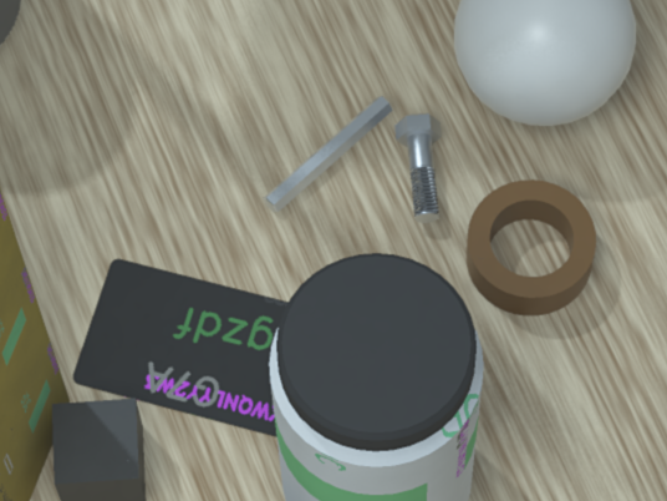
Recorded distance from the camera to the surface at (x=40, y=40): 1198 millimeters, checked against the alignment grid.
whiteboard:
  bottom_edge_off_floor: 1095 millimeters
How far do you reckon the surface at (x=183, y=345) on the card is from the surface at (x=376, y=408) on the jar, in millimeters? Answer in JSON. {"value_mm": 207}
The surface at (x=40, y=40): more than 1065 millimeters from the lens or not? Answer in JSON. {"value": true}
